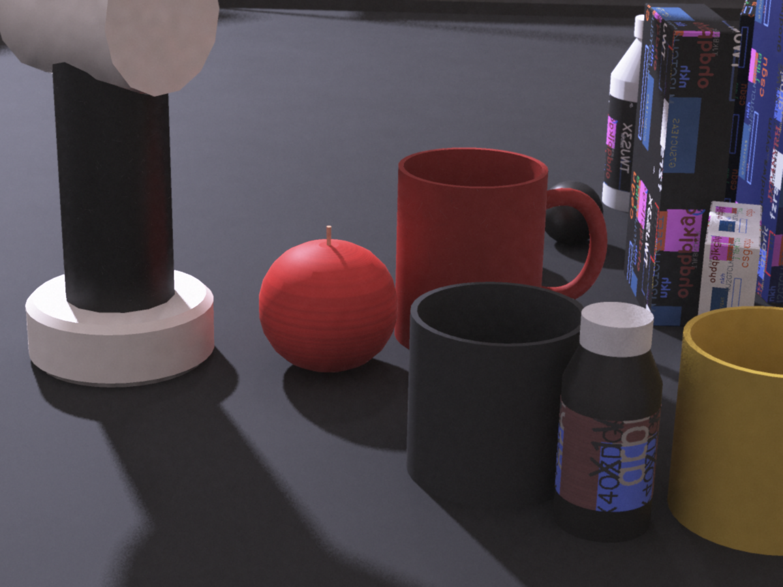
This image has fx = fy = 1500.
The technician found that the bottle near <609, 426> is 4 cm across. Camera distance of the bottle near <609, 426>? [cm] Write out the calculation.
Actual size ≈ 4.0 cm (given)
Edge pixels: (559, 418), (658, 426)
Apparent size = √((658 - 559)² + (426 - 418)²) = 99 px
Depth = focal length · actual size / apparent size = 1500 · 4.0 / 99 = 60.6 cm
